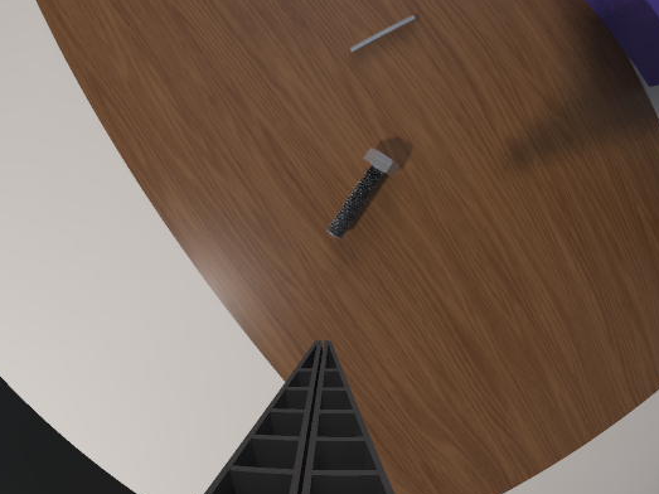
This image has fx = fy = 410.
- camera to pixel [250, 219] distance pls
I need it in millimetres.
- 272 millimetres
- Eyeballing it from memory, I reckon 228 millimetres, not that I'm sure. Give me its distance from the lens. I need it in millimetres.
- 272 millimetres
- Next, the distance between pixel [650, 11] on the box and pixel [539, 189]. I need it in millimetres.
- 149 millimetres
